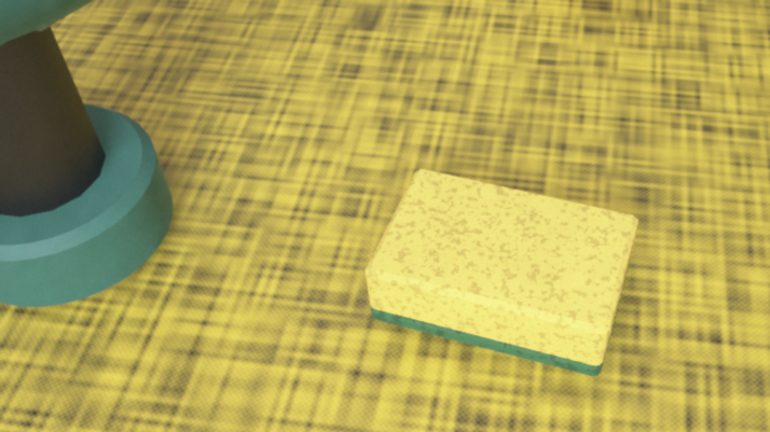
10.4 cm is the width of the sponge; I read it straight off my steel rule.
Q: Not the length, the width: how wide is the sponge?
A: 10.4 cm.
